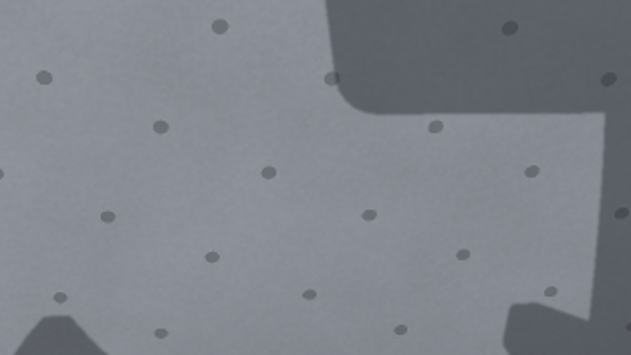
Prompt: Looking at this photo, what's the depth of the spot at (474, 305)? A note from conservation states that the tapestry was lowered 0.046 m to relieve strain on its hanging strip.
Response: ~0.16 m

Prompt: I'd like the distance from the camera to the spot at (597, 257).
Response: ~0.157 m

